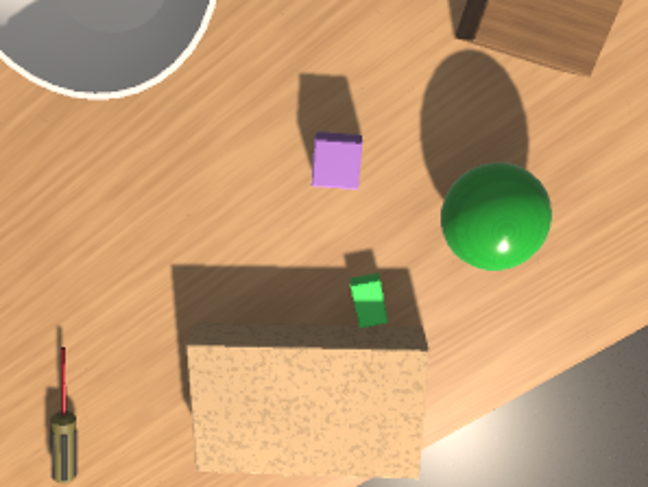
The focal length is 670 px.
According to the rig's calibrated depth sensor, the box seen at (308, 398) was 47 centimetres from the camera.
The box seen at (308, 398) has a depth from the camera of 47 centimetres.
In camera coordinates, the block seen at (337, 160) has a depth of 42.8 centimetres.
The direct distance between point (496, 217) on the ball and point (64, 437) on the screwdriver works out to 36.3 centimetres.
